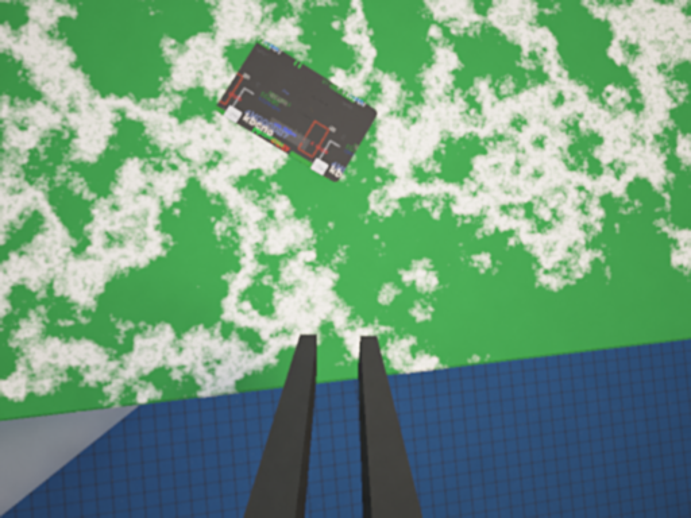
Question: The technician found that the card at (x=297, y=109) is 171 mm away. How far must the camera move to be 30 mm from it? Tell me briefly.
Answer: Going by the figure you gave, it's 141 mm.

